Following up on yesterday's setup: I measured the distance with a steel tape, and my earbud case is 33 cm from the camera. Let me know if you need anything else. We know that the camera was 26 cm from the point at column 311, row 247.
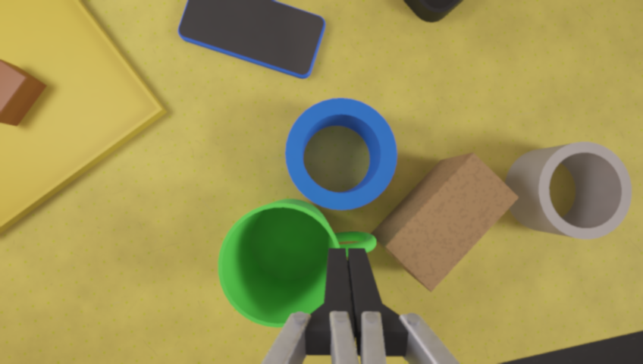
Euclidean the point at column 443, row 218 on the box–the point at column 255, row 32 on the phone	23.4 cm
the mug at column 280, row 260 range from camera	25.8 cm
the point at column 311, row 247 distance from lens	26 cm
